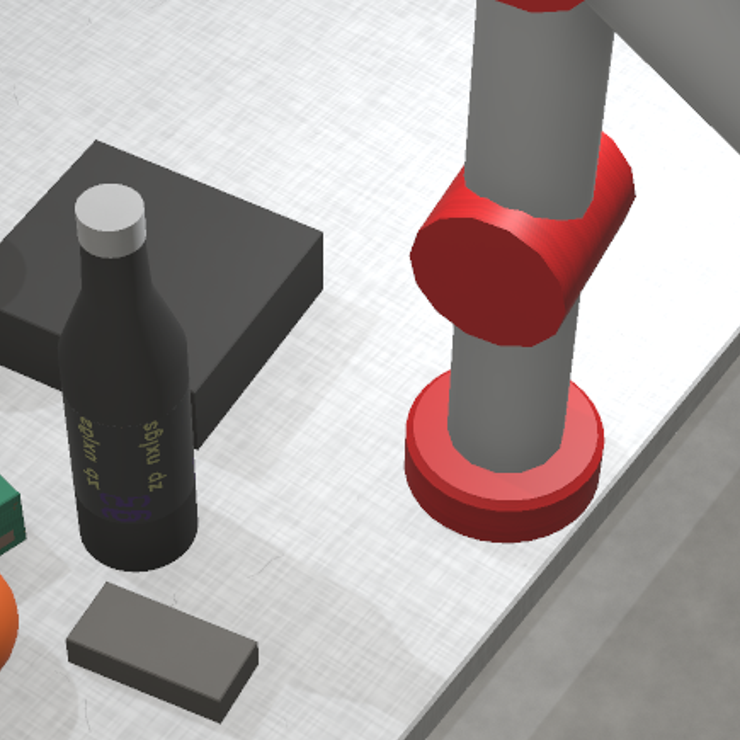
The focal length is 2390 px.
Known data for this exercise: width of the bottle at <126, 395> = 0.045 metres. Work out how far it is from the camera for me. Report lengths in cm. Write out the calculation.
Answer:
Actual span ≈ 4.5 cm, as given
Opposite edges: (62, 382), (187, 372)
Apparent span = √((187 - 62)² + (382 - 372)²) = 125 px
Distance from the camera = focal length · actual span / apparent span = 2390 · 4.5 / 125 = 86.0 cm
